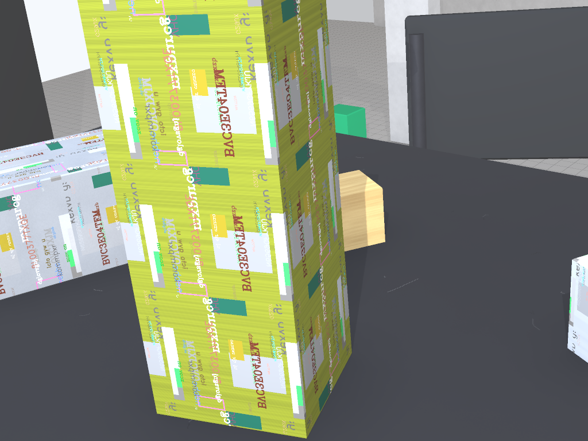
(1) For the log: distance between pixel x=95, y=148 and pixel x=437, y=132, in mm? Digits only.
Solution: 1135
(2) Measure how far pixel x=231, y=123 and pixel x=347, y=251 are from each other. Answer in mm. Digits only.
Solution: 228
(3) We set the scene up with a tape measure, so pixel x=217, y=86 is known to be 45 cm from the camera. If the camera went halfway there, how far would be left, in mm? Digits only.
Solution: 225
